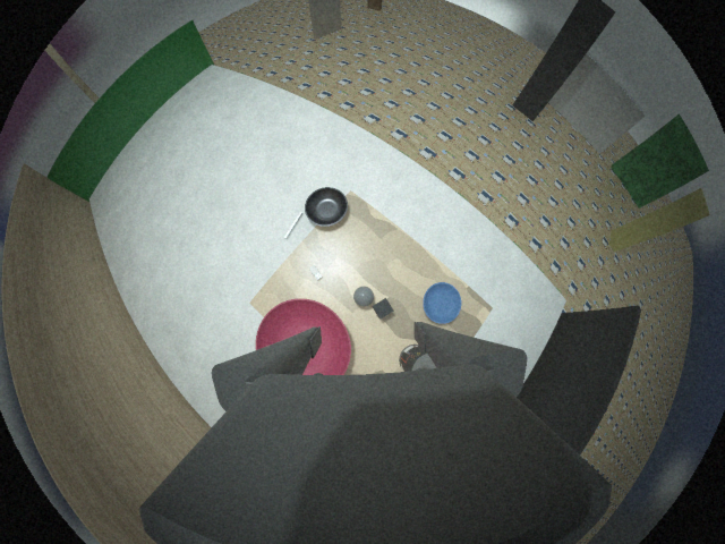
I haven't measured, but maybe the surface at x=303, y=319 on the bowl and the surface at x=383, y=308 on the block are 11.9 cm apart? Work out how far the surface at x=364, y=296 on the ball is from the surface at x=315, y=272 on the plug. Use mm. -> 115 mm
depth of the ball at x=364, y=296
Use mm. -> 445 mm
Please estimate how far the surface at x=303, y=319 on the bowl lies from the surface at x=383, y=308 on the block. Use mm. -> 162 mm
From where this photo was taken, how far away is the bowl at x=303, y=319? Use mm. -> 469 mm
